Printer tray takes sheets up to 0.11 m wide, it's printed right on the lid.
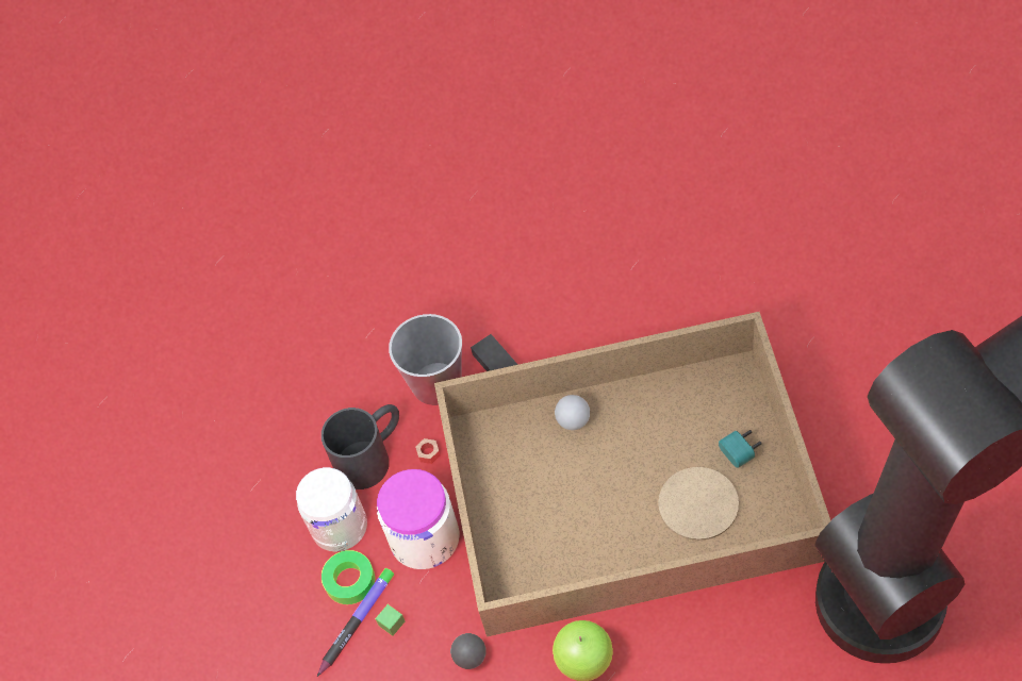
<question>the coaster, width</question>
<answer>0.09 m</answer>
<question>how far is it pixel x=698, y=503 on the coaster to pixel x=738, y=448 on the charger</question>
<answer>0.08 m</answer>
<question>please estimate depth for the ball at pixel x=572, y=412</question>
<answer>1.85 m</answer>
